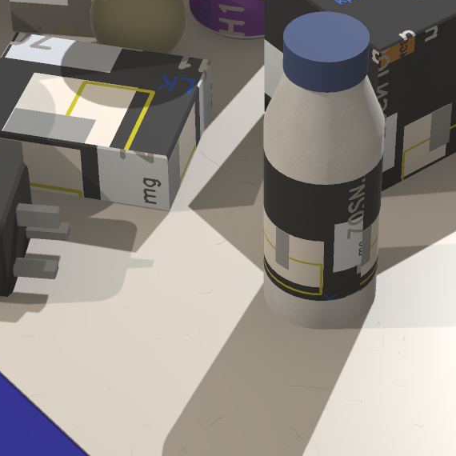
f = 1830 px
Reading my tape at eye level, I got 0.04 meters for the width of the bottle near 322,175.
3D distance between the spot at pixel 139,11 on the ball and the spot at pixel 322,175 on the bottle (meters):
0.17
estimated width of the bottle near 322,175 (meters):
0.04
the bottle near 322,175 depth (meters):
0.61
